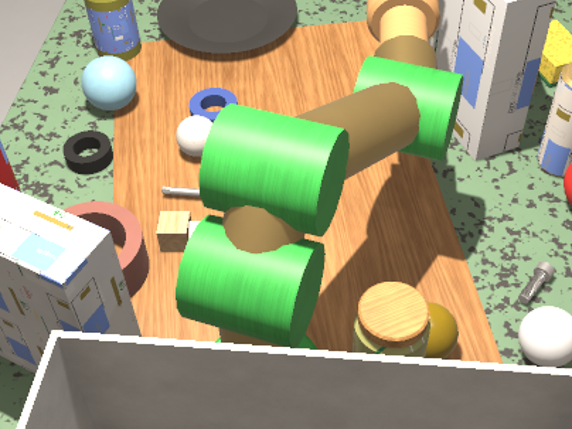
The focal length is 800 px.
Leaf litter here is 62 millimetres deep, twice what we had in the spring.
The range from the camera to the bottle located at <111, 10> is 1019 millimetres.
